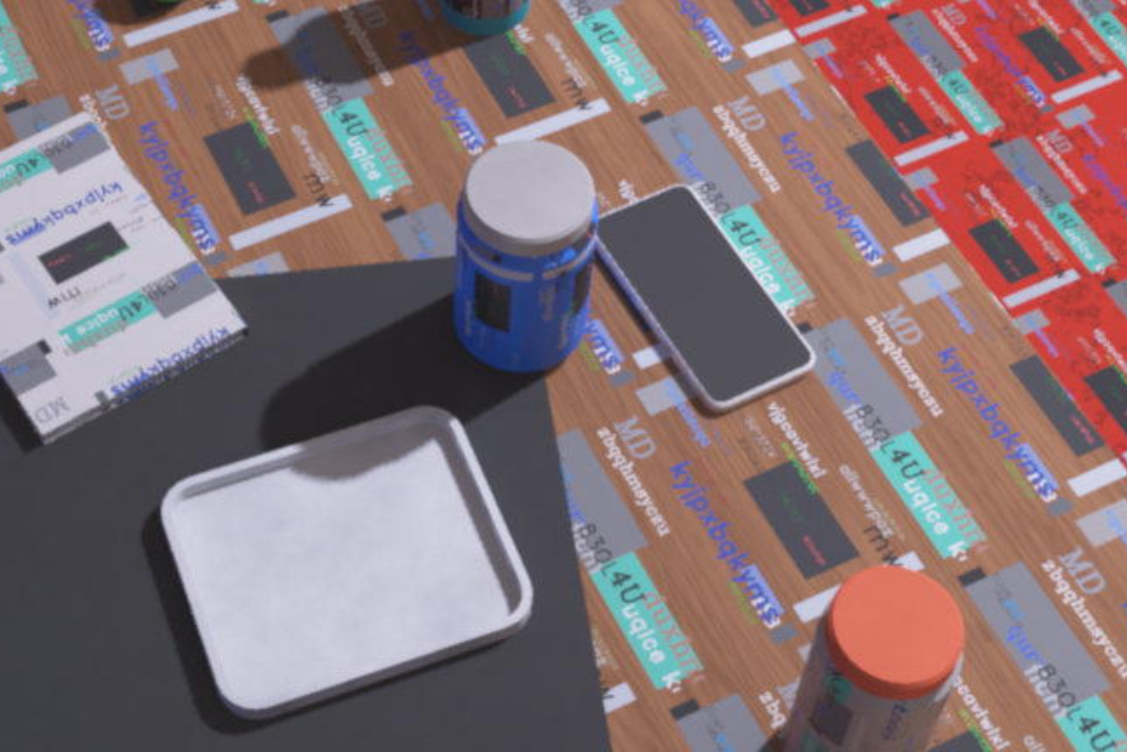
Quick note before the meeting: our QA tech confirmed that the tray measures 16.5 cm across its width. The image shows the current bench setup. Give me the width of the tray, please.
16.5 cm

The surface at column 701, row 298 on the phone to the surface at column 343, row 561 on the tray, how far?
25.5 cm

